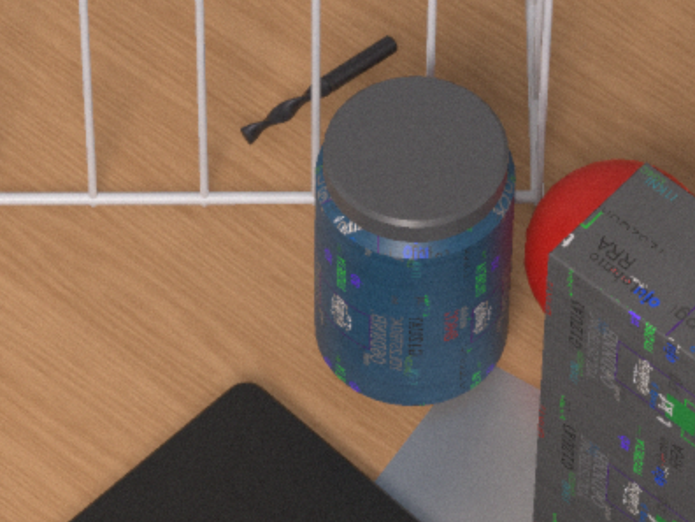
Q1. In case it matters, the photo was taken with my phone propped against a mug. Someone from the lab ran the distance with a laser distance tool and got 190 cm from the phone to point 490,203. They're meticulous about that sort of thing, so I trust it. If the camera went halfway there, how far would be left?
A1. 95 cm

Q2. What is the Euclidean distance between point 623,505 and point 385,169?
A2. About 13 cm

